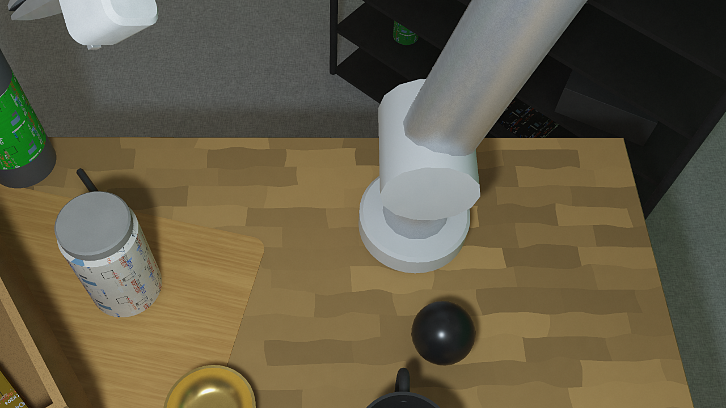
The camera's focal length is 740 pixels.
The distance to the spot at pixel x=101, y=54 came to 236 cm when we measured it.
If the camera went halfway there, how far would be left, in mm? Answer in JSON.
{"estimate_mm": 1180}
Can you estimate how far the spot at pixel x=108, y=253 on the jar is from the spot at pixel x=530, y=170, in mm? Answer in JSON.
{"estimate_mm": 627}
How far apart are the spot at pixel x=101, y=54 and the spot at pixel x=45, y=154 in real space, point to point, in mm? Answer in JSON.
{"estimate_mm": 1411}
